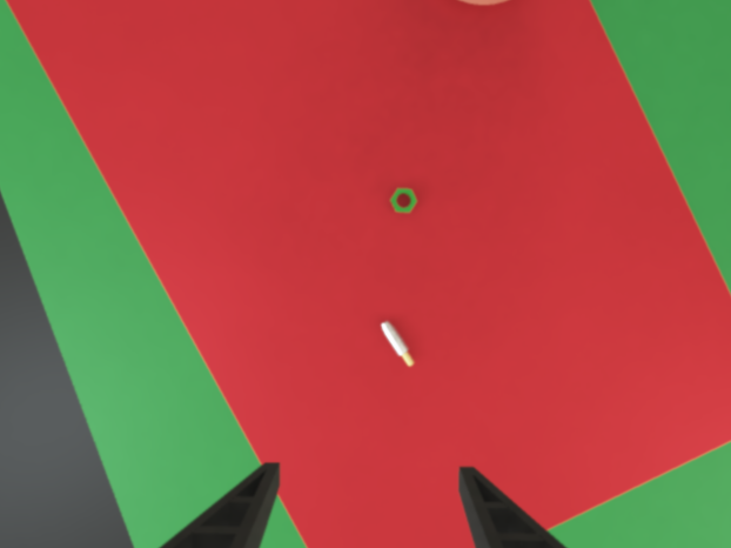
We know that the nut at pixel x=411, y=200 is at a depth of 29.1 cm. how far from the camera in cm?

29.1 cm

